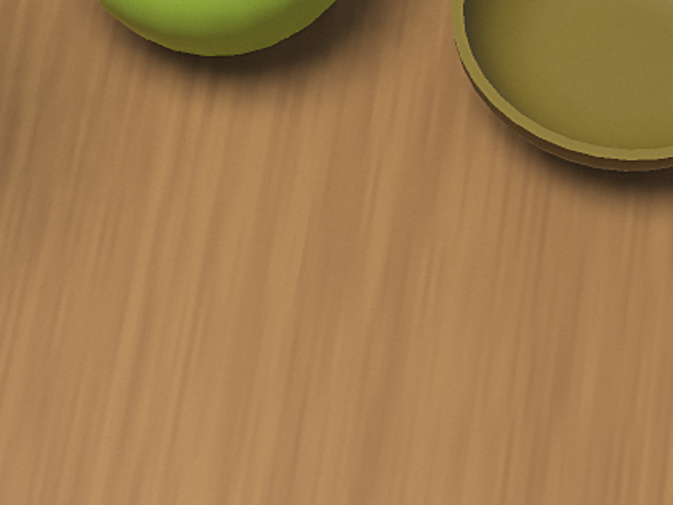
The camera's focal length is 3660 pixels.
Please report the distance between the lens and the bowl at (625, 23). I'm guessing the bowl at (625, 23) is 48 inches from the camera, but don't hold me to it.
36.2 inches.
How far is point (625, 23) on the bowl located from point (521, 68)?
1.2 inches.
